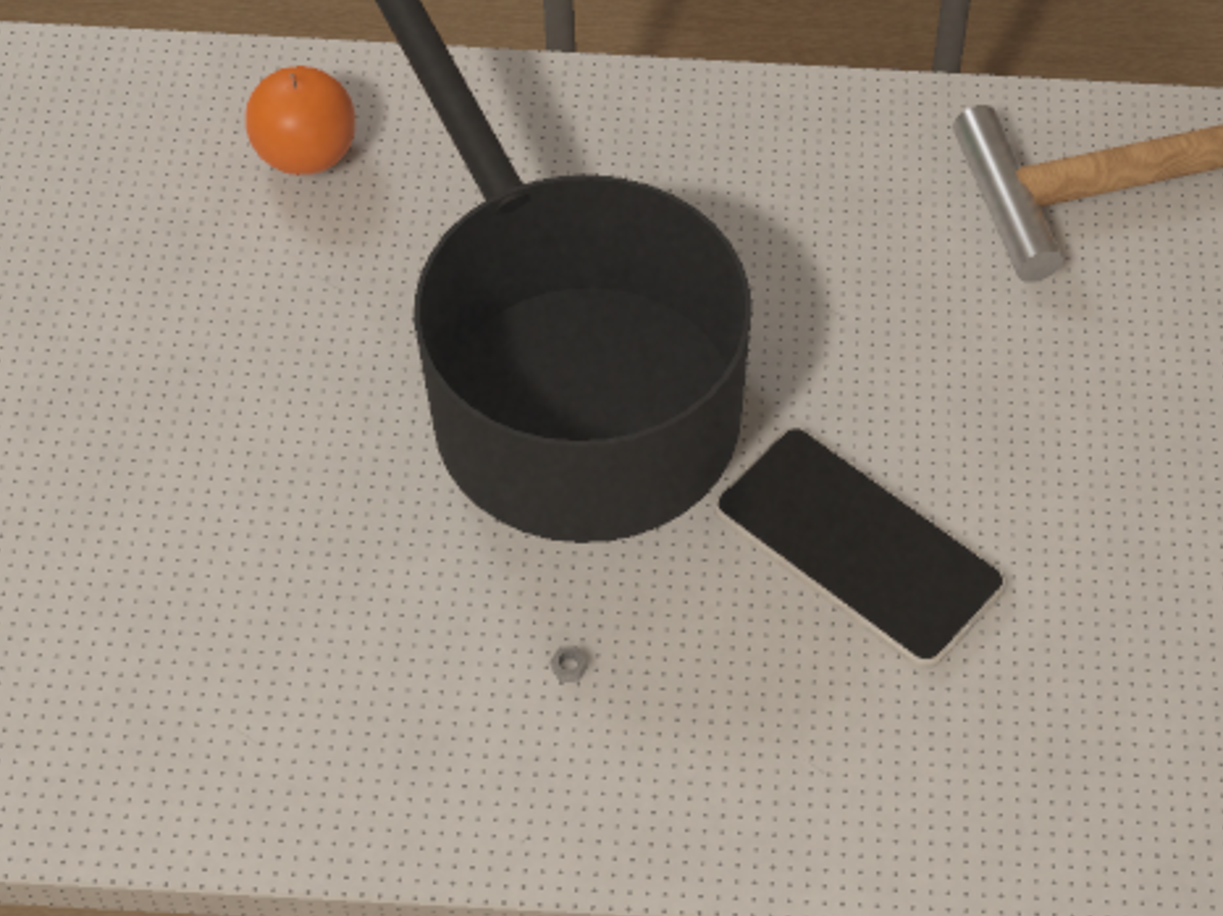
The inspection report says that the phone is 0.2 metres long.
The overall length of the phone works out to 0.2 metres.
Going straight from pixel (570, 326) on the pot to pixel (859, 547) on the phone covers 0.29 metres.
